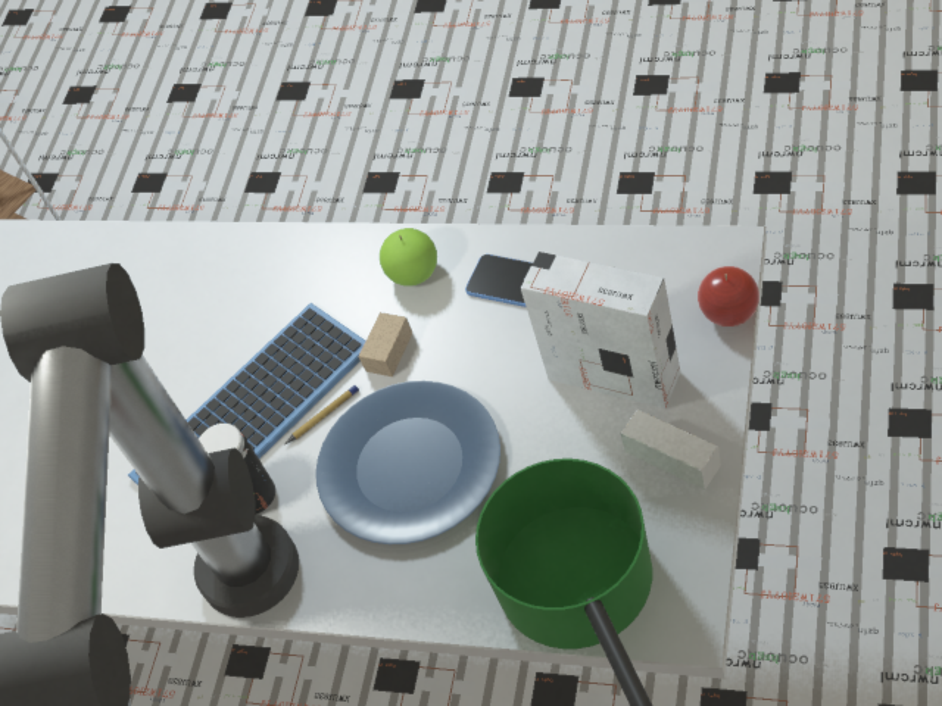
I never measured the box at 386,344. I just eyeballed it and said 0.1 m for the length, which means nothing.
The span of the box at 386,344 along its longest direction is 0.09 m.
